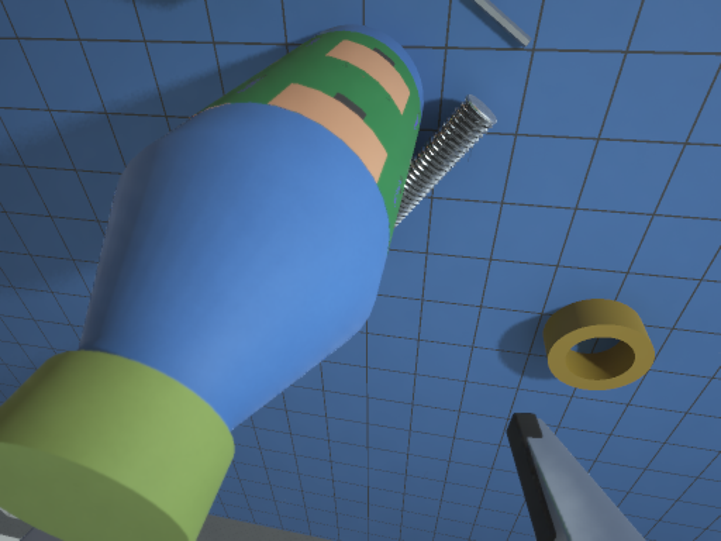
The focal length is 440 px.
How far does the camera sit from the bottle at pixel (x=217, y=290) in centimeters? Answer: 6.5 centimeters
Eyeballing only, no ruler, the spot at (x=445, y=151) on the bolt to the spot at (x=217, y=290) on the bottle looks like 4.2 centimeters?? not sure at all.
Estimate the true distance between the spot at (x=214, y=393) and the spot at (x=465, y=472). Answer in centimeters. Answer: 33.2 centimeters
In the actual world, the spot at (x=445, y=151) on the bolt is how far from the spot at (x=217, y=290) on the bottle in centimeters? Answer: 13.2 centimeters
